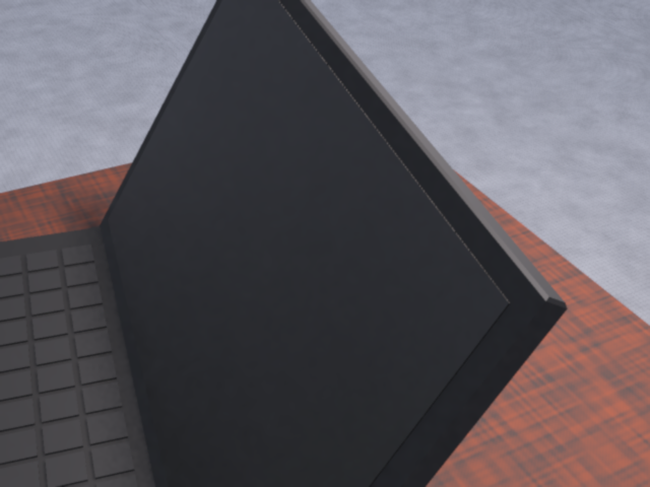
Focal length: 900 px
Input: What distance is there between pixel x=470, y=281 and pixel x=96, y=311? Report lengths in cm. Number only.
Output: 26.4
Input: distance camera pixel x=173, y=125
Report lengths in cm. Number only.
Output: 46.8
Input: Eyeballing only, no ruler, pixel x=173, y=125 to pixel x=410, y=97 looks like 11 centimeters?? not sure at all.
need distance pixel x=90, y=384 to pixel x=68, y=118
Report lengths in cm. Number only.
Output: 160.9
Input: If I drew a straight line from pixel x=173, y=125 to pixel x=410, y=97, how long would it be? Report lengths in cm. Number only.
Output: 162.9
